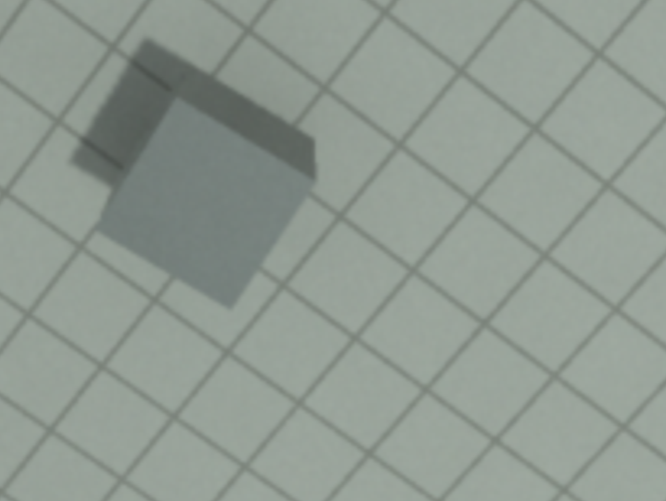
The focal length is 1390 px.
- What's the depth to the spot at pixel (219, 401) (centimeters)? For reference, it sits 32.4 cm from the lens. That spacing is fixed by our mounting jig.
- 32.4 cm.
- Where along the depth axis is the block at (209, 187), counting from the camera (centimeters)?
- 27.3 cm.
